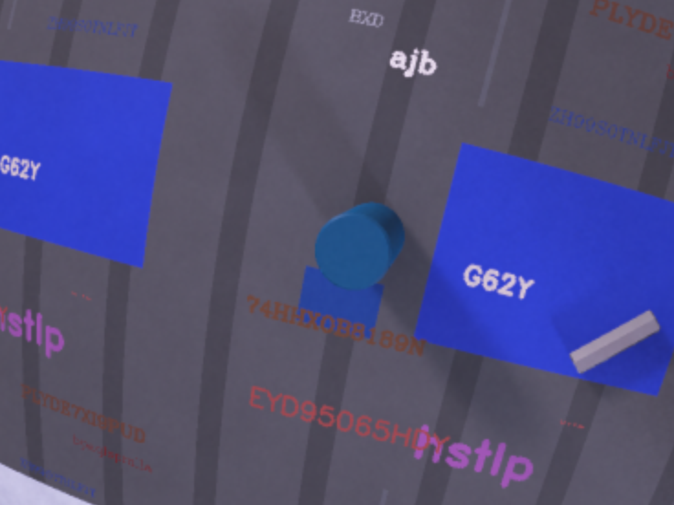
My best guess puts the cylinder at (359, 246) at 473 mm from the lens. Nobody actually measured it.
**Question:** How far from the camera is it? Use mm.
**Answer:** 184

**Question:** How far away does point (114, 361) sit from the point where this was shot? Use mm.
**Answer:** 256

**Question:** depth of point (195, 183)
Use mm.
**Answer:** 234

